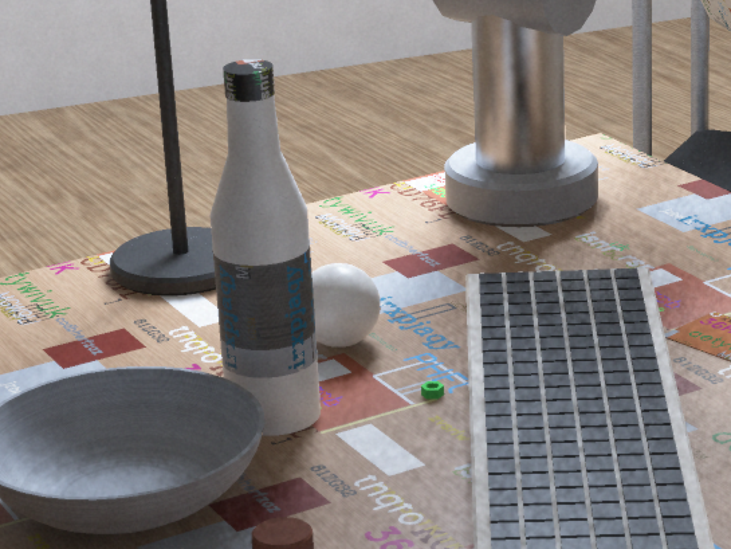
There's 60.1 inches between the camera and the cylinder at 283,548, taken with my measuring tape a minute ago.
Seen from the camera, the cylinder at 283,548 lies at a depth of 60.1 inches.
